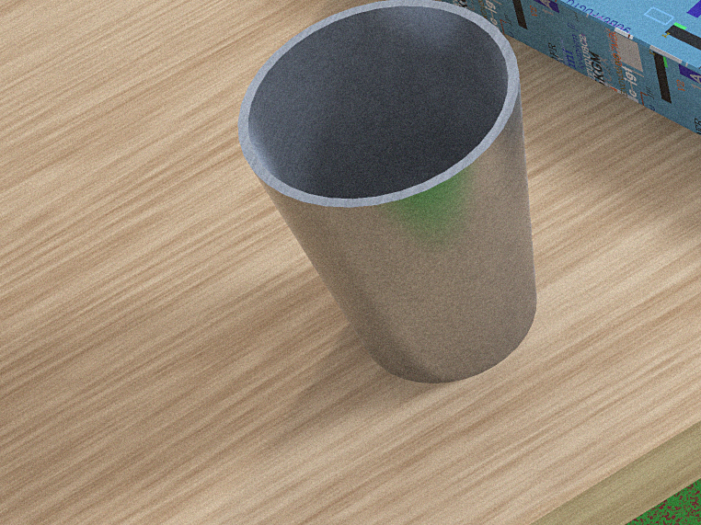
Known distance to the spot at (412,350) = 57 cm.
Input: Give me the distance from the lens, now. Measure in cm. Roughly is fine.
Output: 57
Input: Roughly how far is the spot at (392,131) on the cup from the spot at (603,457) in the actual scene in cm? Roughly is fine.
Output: 11
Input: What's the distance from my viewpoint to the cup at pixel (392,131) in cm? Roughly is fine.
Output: 59
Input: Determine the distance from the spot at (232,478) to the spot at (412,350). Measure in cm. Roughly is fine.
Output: 6
